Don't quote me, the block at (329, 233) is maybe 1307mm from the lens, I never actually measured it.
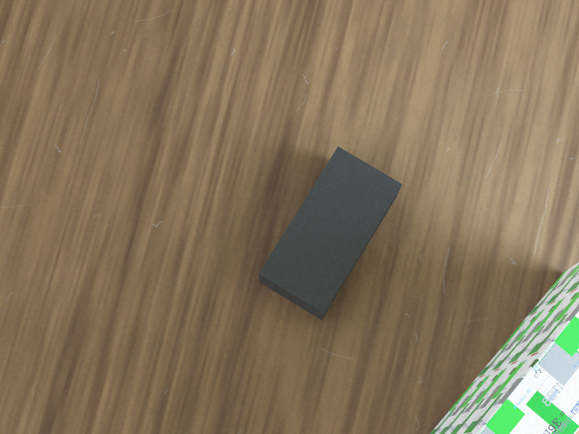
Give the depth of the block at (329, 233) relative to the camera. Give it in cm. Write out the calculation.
Real span ≈ 10.2 cm
Endpoints: (288, 299), (370, 165)
Span in the image = √((370 - 288)² + (299 - 165)²) = 157 px
Focal length ≈ 1170 px
Distance from the camera = focal length · real span / span in the image = 1170 · 10.2 / 157 = 76.0 cm
